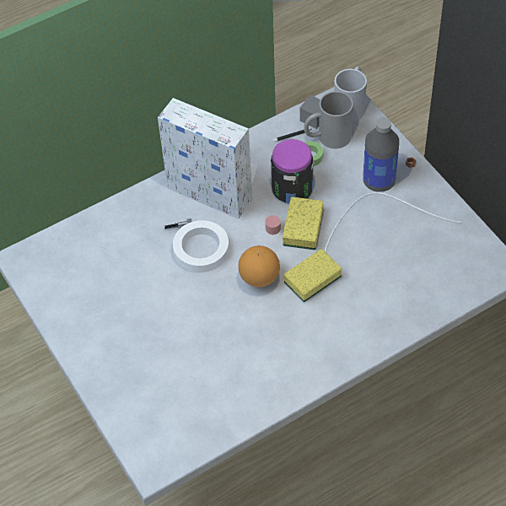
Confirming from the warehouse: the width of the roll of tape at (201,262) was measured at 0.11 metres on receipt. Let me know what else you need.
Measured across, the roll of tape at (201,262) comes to 0.11 metres.
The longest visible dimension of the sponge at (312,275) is 0.1 metres.
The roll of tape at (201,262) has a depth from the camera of 2.51 metres.
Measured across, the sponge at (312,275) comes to 0.07 metres.
